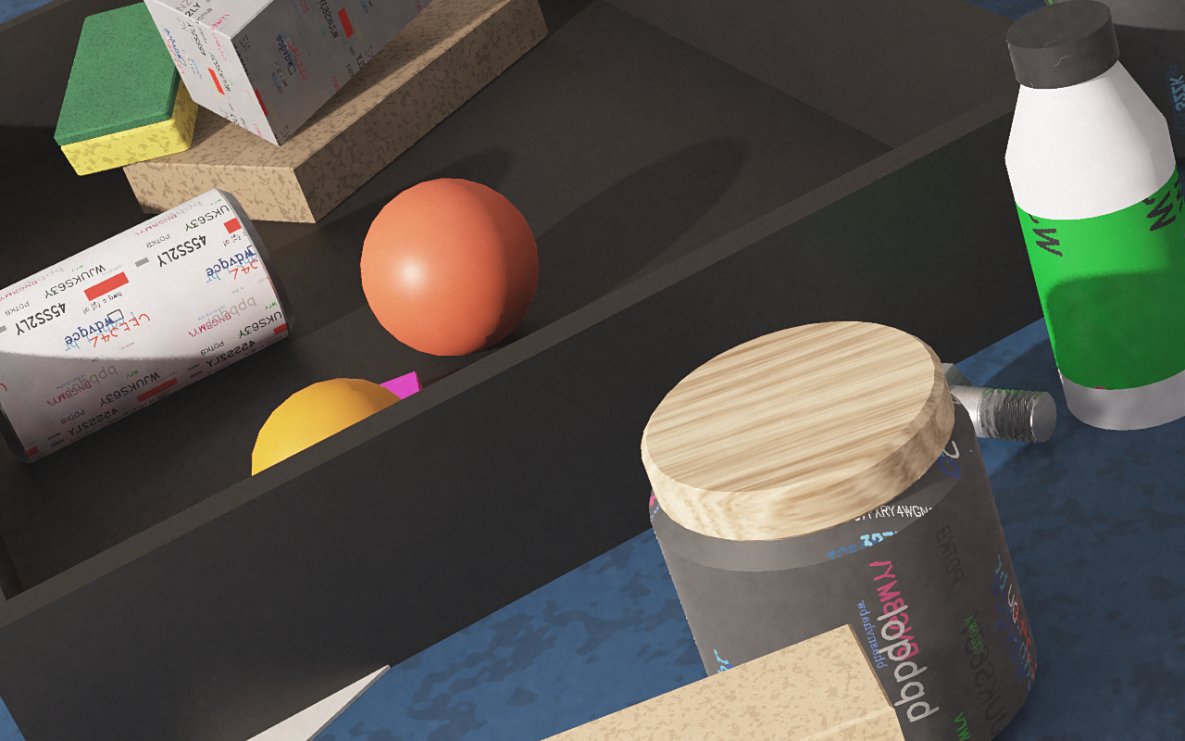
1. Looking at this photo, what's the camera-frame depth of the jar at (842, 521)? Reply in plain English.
The jar at (842, 521) has a depth from the camera of 546 mm.
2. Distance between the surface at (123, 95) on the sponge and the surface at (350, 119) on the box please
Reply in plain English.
The distance from the surface at (123, 95) on the sponge to the surface at (350, 119) on the box is 114 mm.
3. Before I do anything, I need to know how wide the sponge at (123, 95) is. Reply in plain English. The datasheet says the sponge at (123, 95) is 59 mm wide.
For the sponge at (123, 95), the width is 59 mm.
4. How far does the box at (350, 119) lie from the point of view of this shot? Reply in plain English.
Relative to the camera, the box at (350, 119) sits at a depth of 1028 mm.
